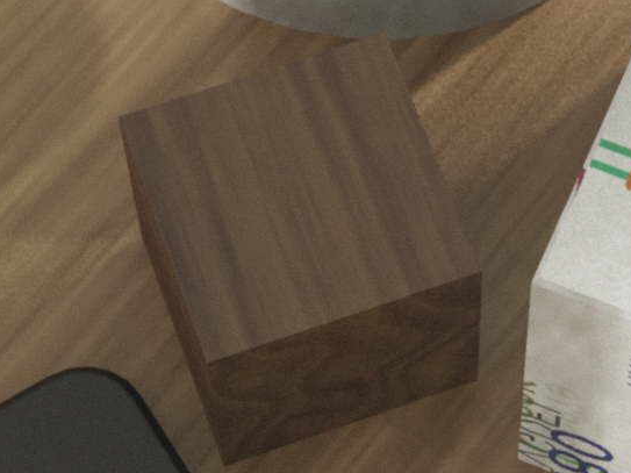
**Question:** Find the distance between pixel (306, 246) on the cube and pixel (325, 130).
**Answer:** 18mm

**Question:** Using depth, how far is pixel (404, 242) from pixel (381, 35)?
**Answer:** 33mm

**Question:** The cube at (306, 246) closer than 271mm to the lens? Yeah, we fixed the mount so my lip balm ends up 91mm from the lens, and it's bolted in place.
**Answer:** no

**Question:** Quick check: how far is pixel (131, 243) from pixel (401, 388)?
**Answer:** 50mm

